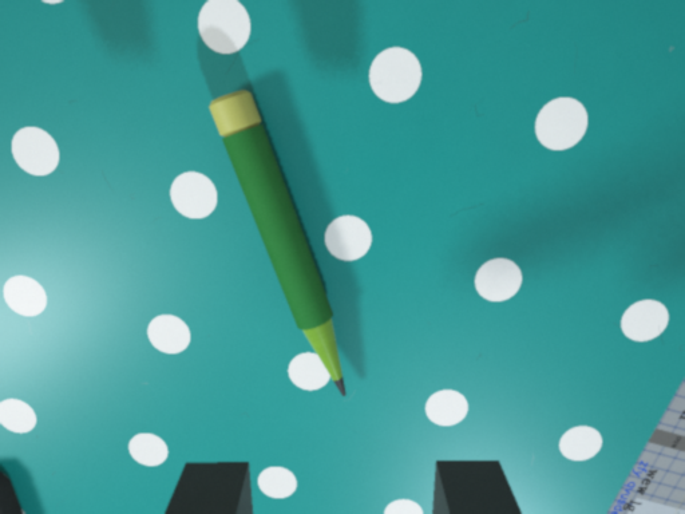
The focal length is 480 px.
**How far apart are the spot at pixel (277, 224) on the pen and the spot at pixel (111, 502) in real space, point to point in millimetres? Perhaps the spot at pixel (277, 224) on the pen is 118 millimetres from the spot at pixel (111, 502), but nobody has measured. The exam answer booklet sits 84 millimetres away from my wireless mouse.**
about 122 millimetres

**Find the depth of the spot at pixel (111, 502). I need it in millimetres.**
about 167 millimetres

